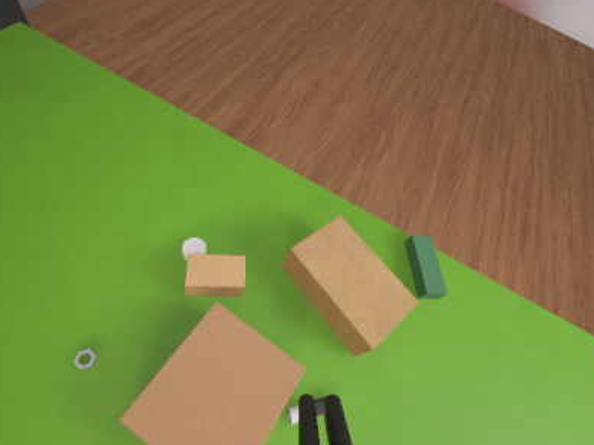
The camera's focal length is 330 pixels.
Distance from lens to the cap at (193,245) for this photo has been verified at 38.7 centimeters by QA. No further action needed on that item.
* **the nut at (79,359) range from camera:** 31.6 centimeters
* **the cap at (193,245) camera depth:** 38.7 centimeters
